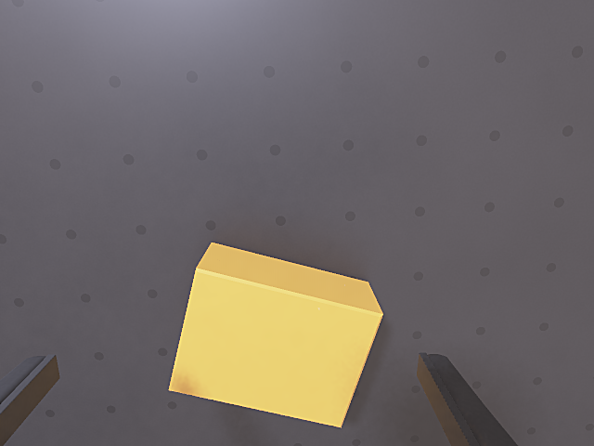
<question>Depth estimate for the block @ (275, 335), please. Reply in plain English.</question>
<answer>Approximately 0.139 metres.</answer>
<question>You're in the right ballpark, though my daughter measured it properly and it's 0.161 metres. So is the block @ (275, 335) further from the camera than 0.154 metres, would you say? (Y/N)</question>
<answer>Y</answer>
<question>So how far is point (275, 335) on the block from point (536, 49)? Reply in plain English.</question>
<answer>Straight line: 0.162 metres.</answer>
